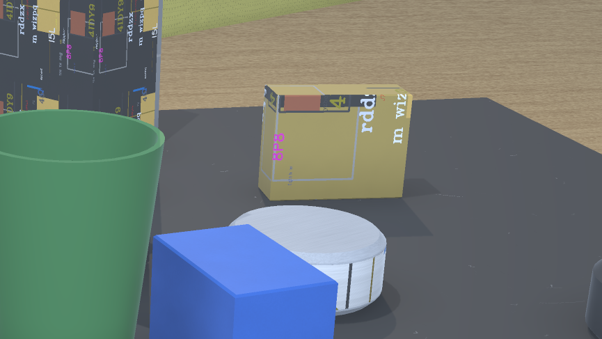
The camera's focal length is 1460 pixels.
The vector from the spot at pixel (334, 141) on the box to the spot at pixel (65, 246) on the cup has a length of 0.355 m.
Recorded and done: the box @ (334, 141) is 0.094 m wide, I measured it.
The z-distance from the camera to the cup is 0.604 m.
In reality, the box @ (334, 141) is 0.094 m wide.
